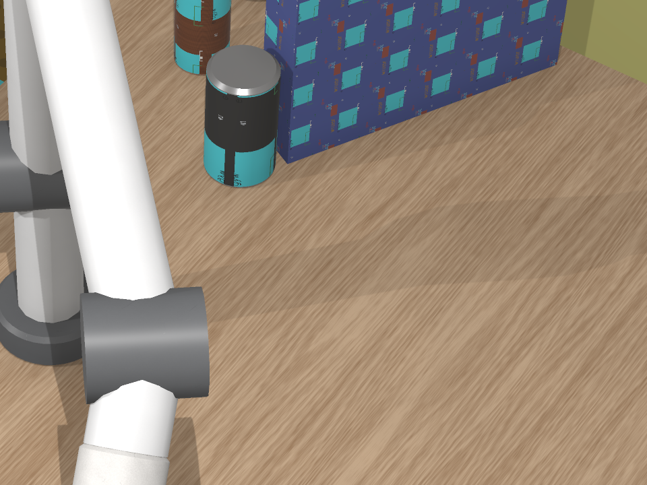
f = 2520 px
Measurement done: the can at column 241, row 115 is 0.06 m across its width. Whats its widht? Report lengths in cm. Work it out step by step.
Real size = 6.0 cm (as stated)
There's nothing to calculate: the width is 6.0 cm.
